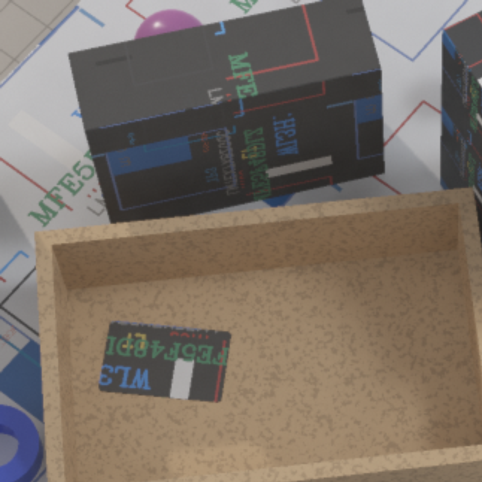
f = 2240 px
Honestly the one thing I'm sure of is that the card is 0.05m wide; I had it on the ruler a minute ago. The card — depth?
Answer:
1.51m from the camera.
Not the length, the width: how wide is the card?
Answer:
0.05m wide.
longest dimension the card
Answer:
It's 0.08m long.
